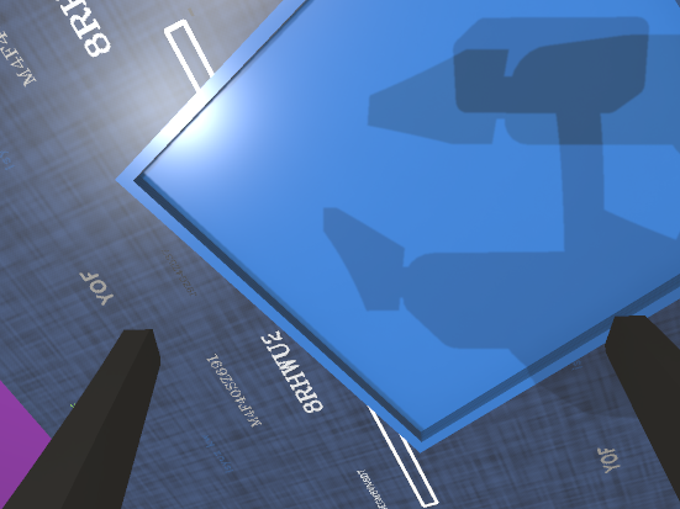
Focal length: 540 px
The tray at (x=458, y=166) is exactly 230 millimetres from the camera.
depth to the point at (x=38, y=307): 276 millimetres
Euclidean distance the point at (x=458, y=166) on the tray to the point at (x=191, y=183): 117 millimetres
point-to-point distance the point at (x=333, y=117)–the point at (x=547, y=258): 116 millimetres
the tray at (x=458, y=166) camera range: 230 millimetres
